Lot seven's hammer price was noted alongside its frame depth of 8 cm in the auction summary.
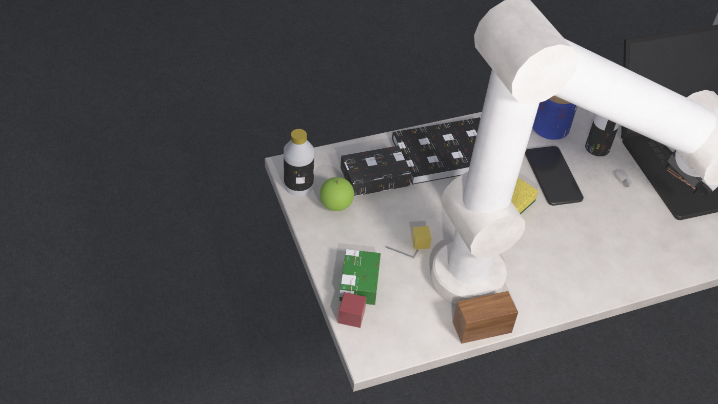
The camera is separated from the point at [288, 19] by 359 cm.
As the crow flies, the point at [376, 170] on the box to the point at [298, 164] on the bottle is 17 cm.
